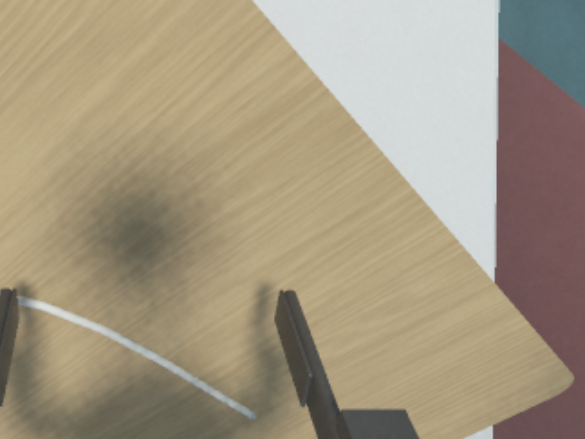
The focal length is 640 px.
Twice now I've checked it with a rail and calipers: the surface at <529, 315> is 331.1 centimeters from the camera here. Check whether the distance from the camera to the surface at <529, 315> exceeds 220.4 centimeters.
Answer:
yes
